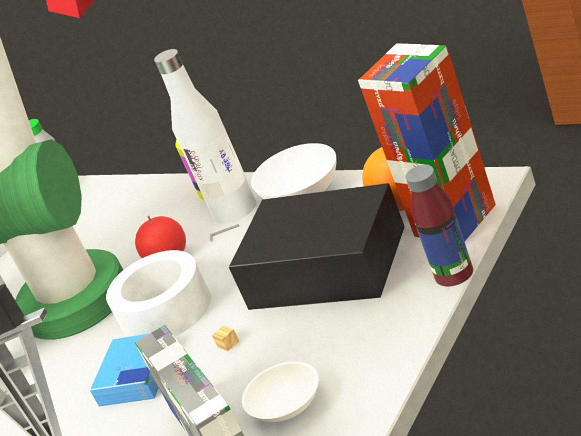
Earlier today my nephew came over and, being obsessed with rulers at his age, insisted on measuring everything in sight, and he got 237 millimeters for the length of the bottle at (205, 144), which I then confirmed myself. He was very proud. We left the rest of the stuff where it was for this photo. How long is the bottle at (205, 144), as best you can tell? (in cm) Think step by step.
True span ≈ 23.7 cm (as stated)
No estimate is needed, so the answer is 23.7 cm.
